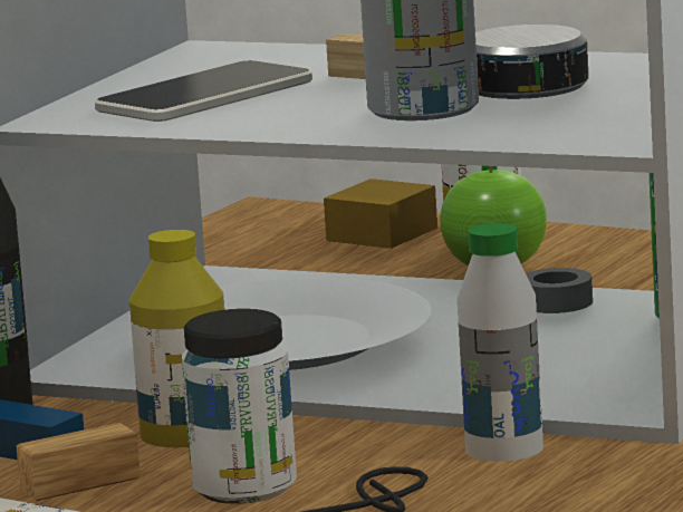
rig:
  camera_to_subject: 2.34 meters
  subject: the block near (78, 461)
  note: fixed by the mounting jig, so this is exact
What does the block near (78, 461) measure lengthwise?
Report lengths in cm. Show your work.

Depth = 234.0 cm (from the question)
Endpoints: (19, 474), (137, 448)
Size in the image = √((137 − 19)² + (474 − 448)²) = 121 px
Focal length ≈ 3320 px
True size = depth × size in the image ÷ focal length = 234.0 × 121 ÷ 3320 = 8.5 cm
